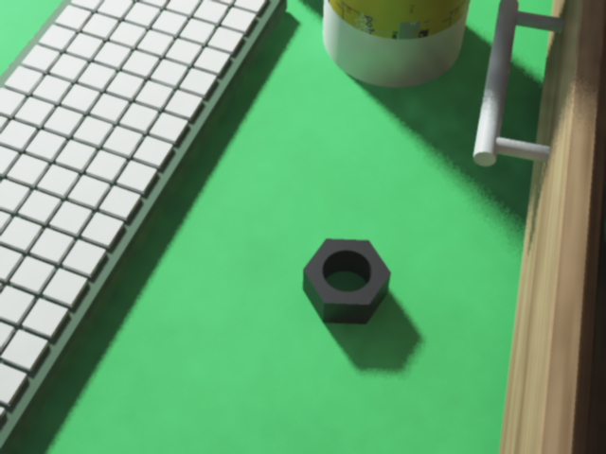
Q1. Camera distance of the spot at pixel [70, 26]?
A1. 57.5 centimetres

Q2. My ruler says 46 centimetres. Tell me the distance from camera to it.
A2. 46 centimetres

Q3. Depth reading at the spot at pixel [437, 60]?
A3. 45 centimetres

